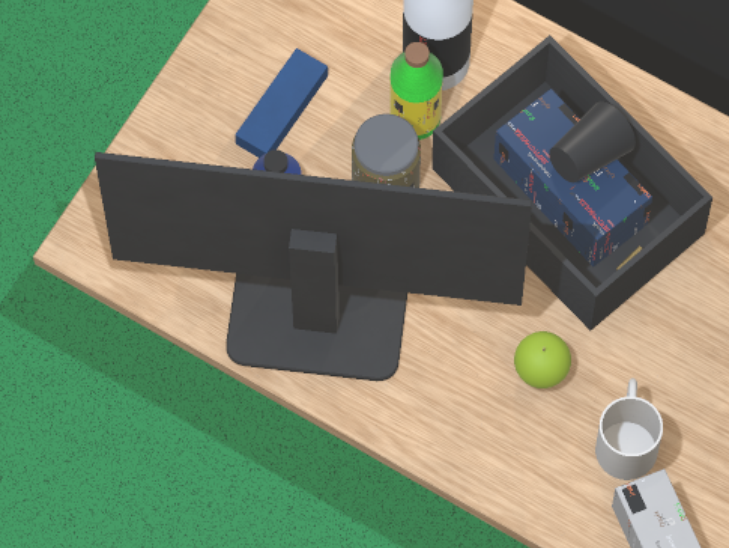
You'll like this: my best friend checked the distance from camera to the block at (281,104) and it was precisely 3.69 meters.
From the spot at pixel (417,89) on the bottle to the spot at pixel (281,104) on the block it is 0.17 meters.
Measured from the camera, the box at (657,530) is 3.48 meters away.
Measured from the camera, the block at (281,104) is 3.69 meters away.
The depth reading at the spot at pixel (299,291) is 3.52 meters.
